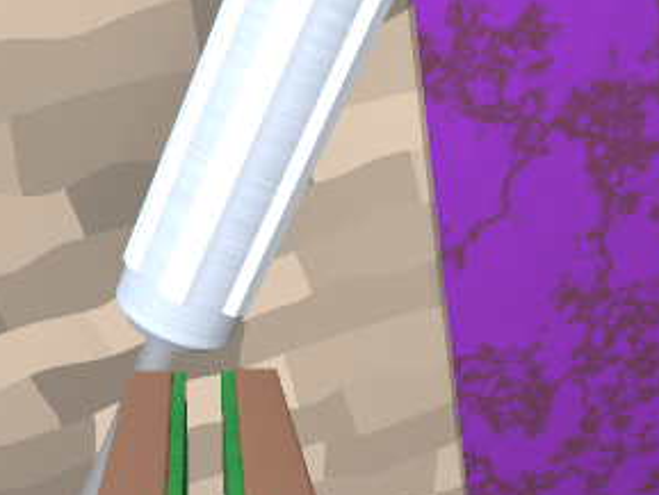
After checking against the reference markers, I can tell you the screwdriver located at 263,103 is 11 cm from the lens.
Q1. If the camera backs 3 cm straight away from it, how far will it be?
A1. 14 cm

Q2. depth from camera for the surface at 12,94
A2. Approximately 12.1 cm

